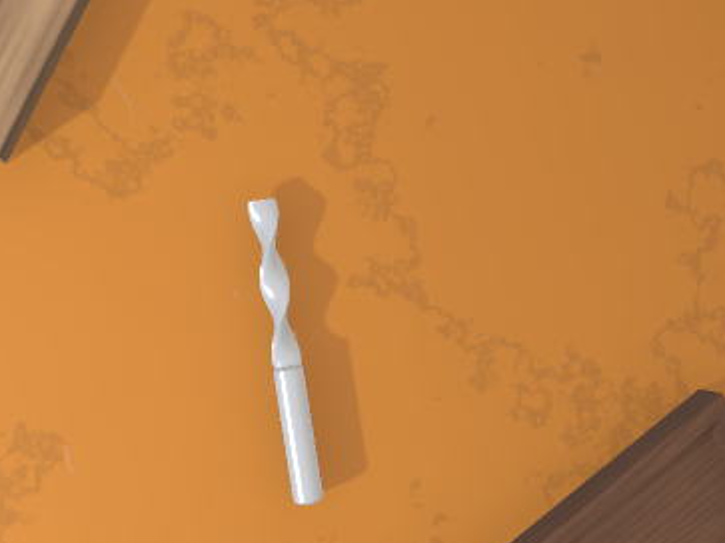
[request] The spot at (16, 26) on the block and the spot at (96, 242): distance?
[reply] 74 millimetres
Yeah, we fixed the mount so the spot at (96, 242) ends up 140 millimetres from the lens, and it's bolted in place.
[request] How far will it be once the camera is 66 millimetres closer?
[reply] 74 millimetres
